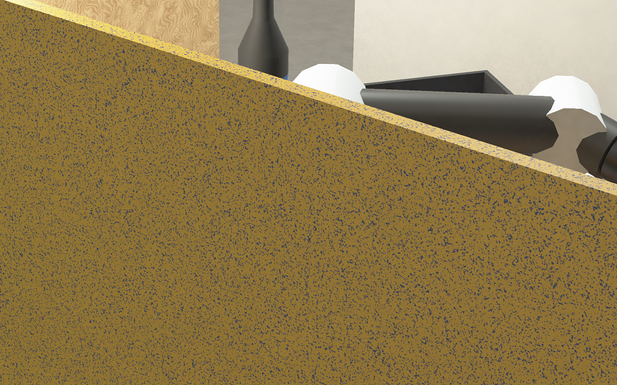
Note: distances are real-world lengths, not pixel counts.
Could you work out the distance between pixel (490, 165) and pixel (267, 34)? 3.2ft
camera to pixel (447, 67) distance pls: 8.9ft
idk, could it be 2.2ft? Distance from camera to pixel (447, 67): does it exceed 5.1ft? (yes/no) Yes
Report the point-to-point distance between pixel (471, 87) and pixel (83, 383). 2.6ft
